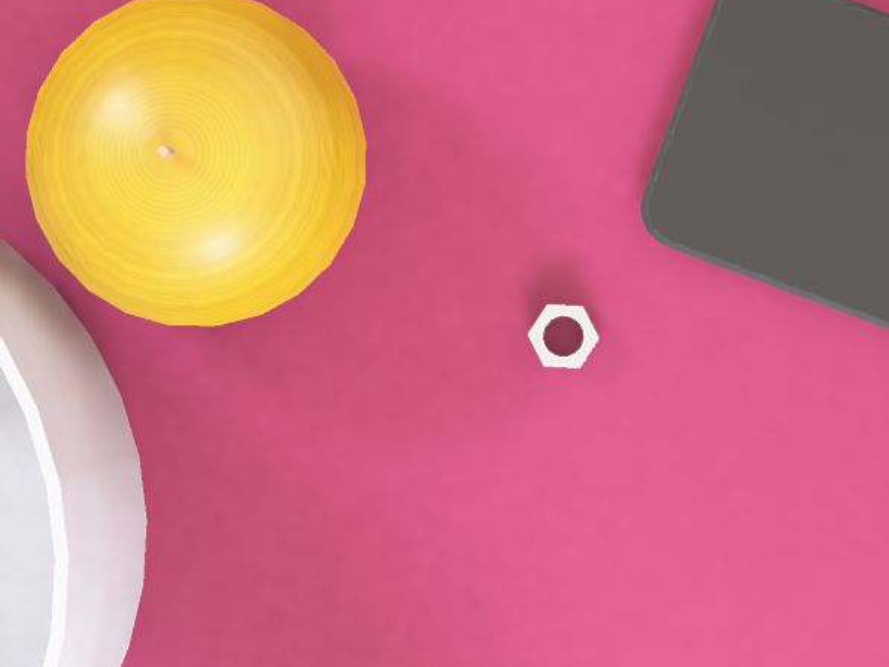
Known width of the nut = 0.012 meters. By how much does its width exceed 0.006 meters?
0.006 meters

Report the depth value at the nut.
~0.634 meters

